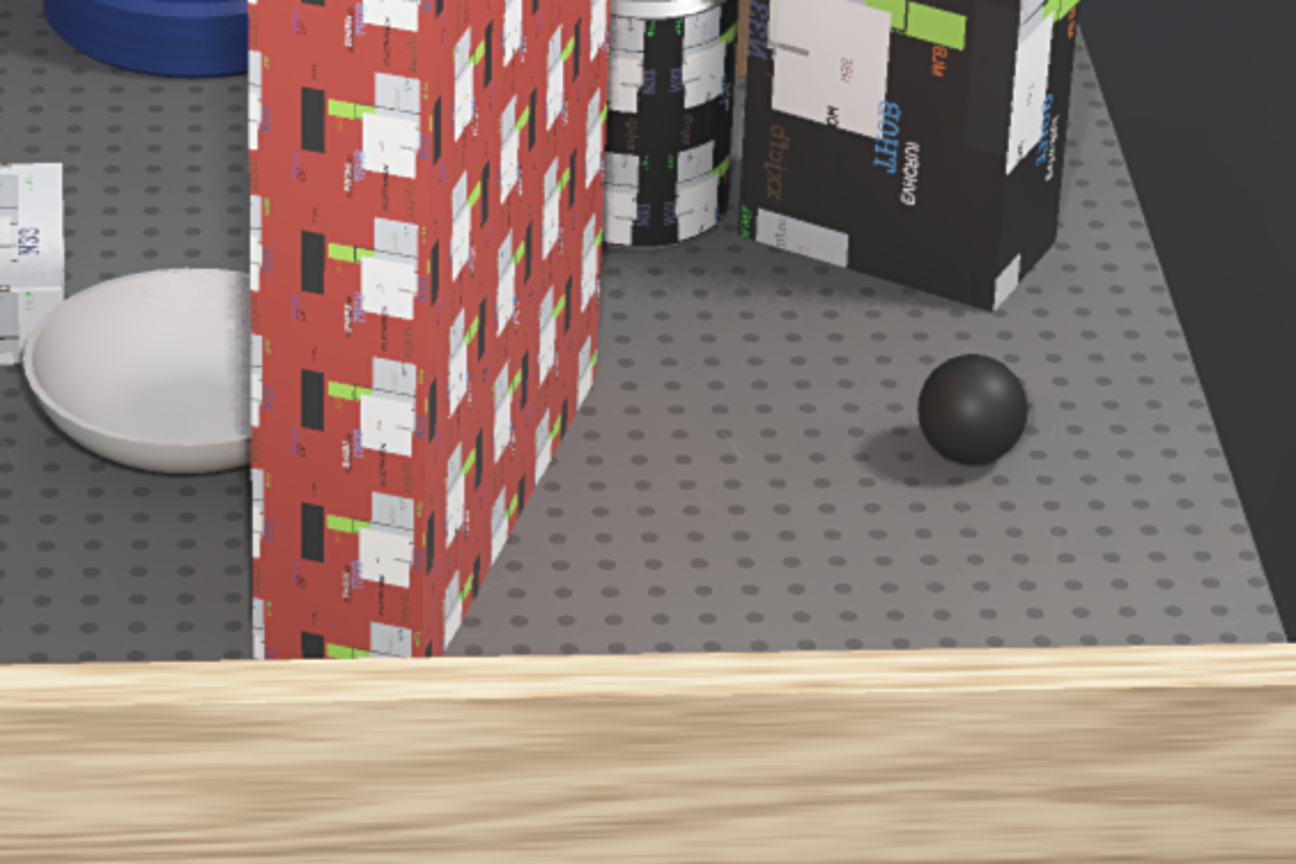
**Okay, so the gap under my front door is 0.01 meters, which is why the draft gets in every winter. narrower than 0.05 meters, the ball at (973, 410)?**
Yes

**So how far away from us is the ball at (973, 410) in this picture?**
1.58 meters

